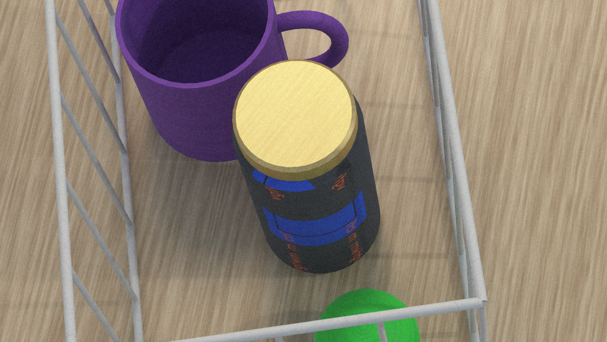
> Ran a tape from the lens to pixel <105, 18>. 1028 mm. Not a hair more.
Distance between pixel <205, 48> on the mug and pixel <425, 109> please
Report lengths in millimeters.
131 mm
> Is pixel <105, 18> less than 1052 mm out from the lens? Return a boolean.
true
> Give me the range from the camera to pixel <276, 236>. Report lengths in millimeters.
It's 913 mm away.
